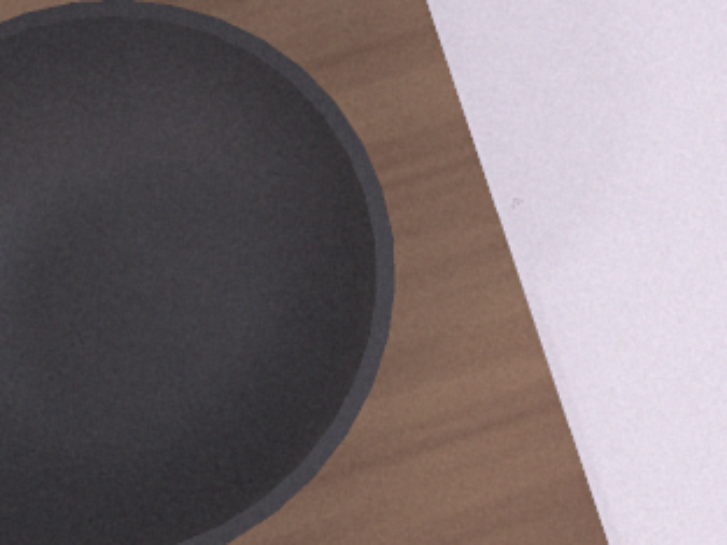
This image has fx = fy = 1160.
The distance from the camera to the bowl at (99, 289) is 0.217 meters.
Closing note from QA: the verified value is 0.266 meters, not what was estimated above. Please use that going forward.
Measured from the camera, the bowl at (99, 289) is 0.266 meters away.
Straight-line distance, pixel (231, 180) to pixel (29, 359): 0.06 meters.
